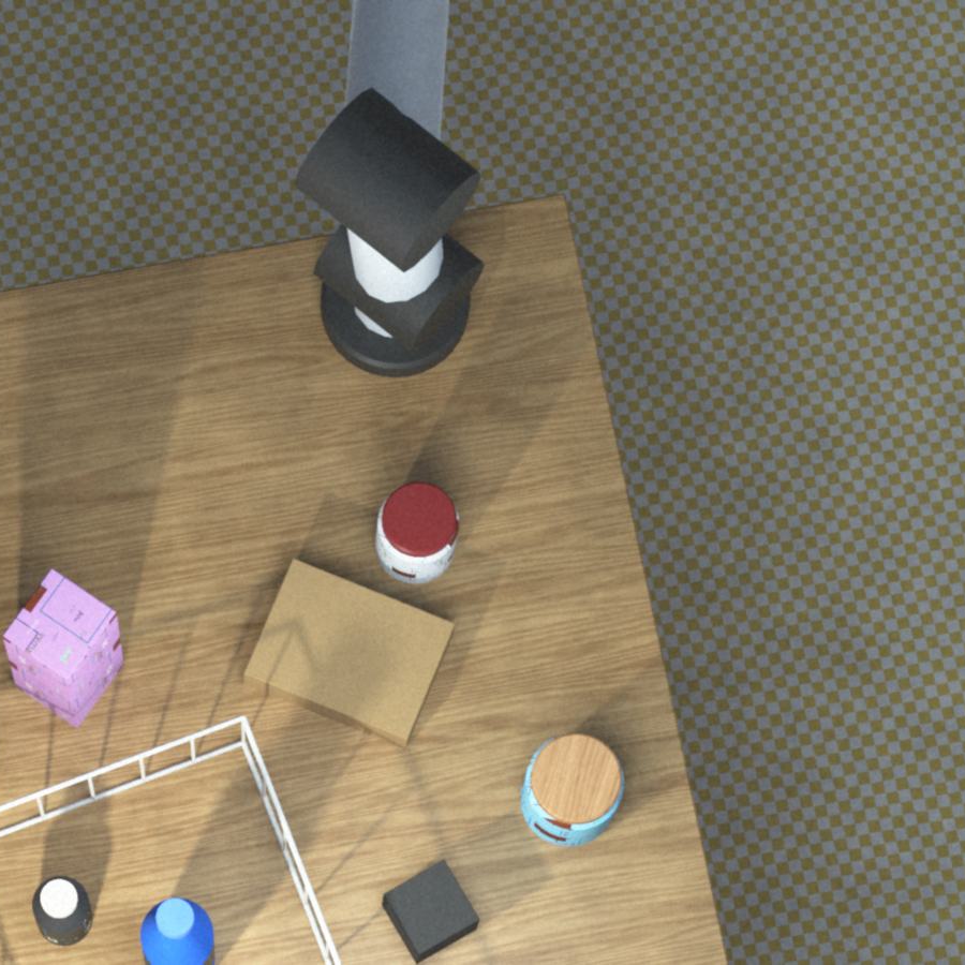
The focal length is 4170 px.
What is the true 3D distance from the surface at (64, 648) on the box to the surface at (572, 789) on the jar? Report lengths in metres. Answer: 0.44
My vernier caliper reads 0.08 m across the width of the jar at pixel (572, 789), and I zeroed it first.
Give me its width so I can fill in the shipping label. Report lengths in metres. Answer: 0.08
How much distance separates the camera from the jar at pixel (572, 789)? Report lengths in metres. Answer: 3.43
